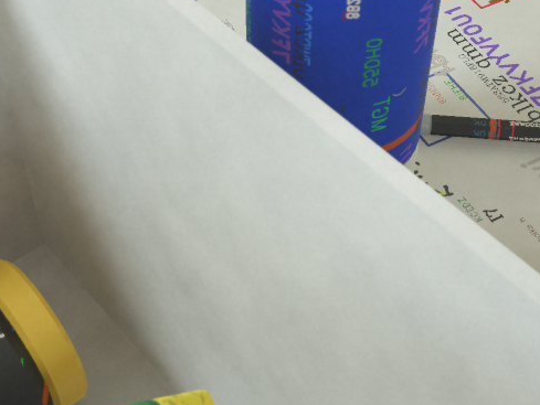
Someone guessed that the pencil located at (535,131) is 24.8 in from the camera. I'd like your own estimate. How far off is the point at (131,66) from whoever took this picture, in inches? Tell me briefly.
I'd estimate 11.7 in.
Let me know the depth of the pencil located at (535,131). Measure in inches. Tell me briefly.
Somewhere near 20.5 in.
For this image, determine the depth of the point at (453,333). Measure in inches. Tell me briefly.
I'd estimate 9.3 in.
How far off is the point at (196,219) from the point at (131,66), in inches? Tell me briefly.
I'd say 2 in.
